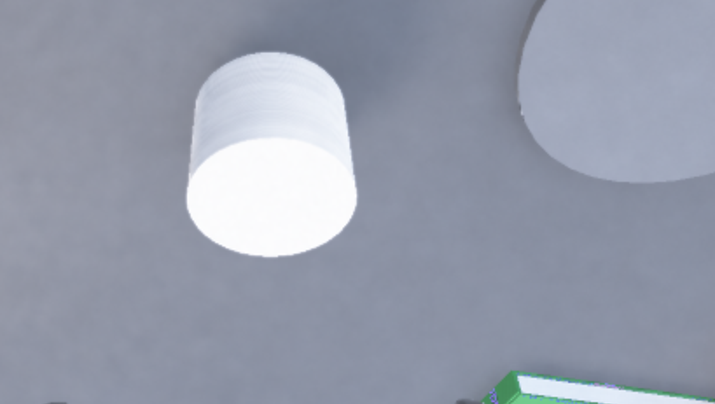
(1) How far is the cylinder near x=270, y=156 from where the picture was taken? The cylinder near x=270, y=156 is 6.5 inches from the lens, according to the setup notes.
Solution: 6.5 inches
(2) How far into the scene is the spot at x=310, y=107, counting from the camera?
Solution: 6.8 inches
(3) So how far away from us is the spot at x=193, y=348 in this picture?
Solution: 11.2 inches
